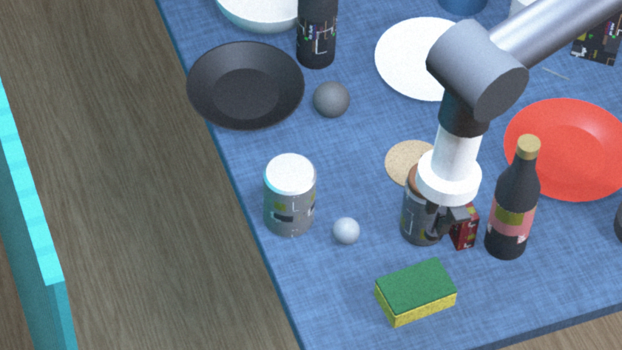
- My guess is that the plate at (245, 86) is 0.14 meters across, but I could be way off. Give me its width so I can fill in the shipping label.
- Roughly 0.18 meters.
